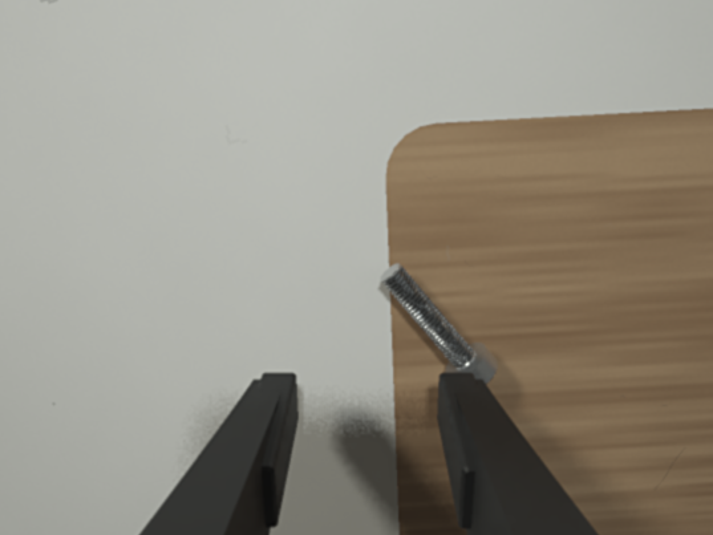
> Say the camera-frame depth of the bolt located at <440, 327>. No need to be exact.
About 13 cm.
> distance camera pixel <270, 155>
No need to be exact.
About 12 cm.
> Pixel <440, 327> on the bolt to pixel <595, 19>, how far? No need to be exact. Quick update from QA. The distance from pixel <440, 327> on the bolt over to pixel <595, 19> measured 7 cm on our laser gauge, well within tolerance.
7 cm.
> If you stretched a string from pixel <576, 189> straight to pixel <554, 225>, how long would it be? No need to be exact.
About 1 cm.
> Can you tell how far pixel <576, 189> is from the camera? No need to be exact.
About 12 cm.
